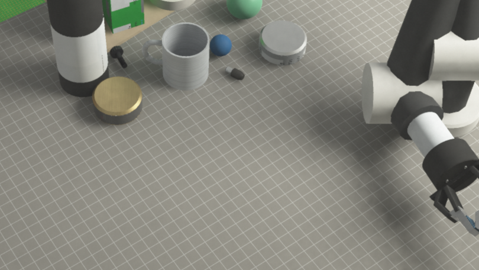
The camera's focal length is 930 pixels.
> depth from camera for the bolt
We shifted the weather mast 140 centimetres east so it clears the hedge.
167 centimetres
